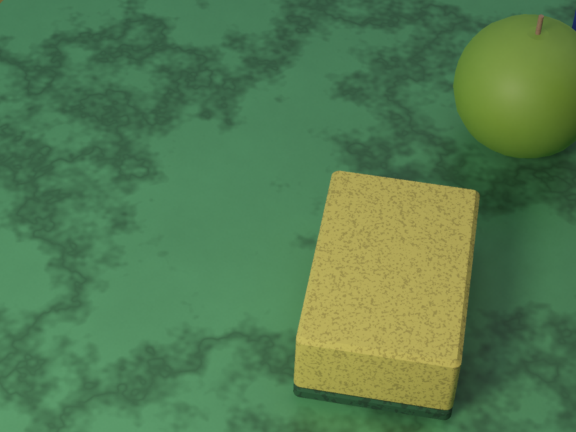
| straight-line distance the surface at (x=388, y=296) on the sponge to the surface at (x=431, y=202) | 60 mm. |
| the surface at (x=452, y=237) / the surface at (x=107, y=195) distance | 171 mm. |
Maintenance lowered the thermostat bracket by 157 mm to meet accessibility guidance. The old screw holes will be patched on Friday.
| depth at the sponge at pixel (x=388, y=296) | 577 mm. |
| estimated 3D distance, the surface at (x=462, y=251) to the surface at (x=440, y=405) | 68 mm. |
